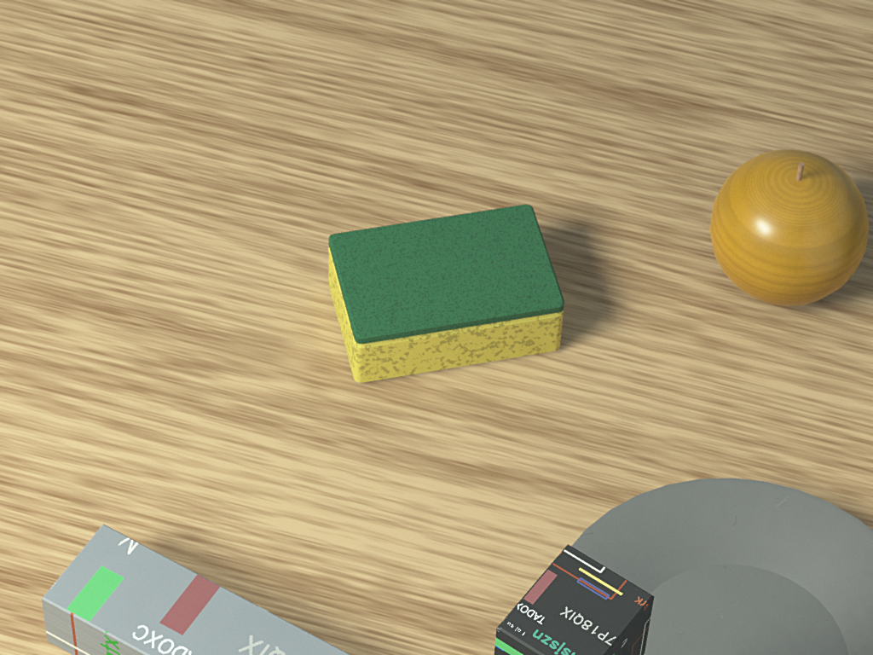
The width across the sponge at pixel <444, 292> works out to 0.07 m.
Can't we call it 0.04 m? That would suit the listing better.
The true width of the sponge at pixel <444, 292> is 0.07 m.
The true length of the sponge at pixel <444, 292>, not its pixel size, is 0.1 m.
